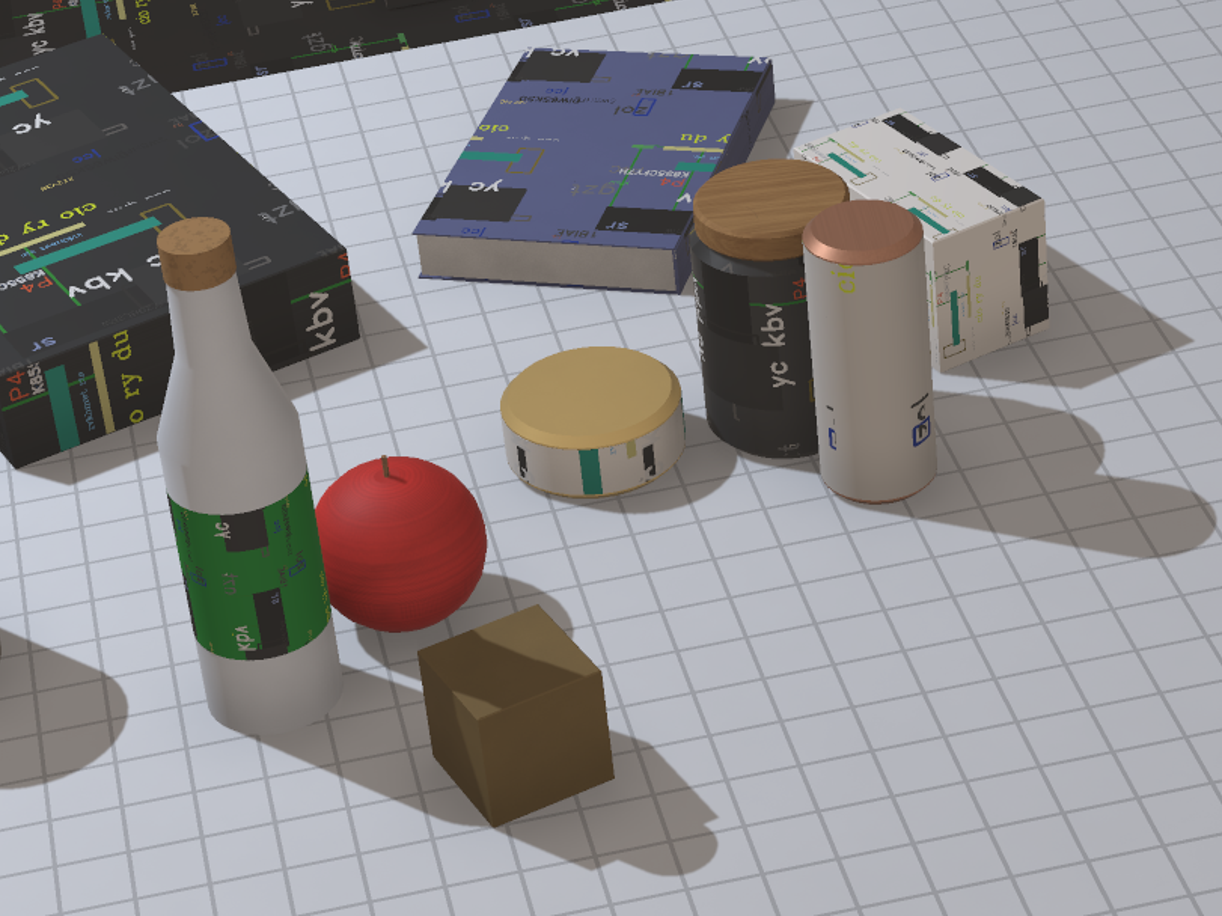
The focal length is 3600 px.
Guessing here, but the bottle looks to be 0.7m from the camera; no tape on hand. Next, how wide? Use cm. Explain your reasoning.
Depth ~ 149.3 cm
Opposite edges: (165, 488), (306, 462)
Apparent size = sqrt((306 - 165)**2 + (488 - 462)**2) = 143 px
True size = depth * apparent size / focal length = 149.3 * 143 / 3600 = 5.9 cm
